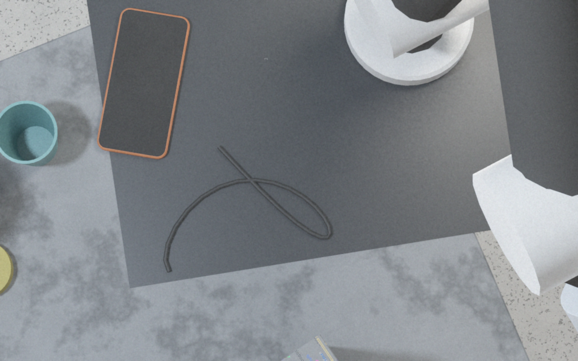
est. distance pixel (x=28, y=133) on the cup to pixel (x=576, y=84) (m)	0.82
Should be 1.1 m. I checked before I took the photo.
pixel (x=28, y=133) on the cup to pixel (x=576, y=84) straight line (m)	1.1
